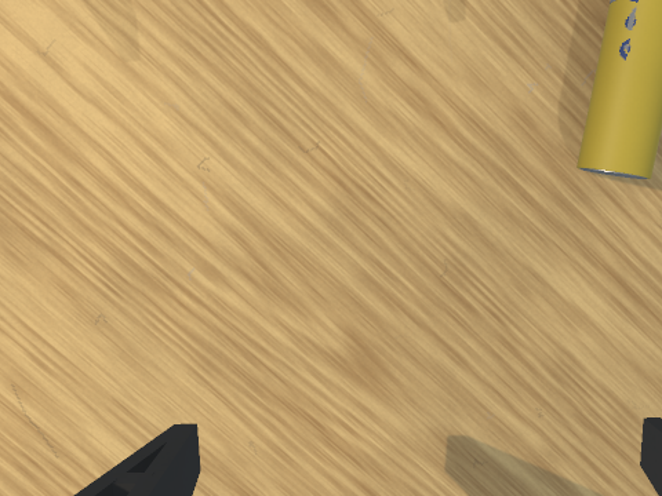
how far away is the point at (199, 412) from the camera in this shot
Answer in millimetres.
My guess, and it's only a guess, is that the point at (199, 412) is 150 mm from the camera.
About 191 millimeters.
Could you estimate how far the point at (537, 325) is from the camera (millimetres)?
About 192 millimeters.
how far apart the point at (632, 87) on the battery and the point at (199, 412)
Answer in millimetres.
About 139 millimeters.
